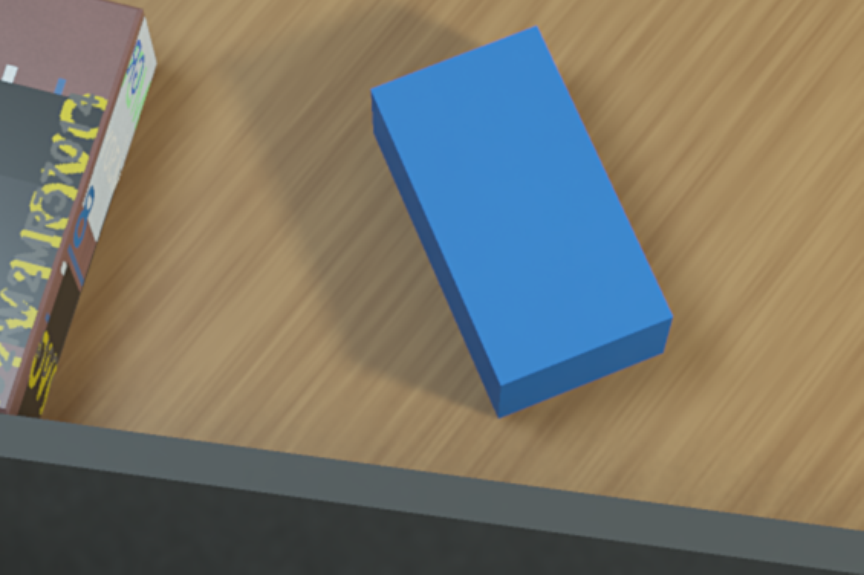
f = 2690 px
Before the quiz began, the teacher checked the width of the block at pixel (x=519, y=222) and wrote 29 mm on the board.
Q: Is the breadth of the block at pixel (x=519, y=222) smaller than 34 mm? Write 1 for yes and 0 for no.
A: 1
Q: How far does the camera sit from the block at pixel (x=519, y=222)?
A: Around 384 mm.
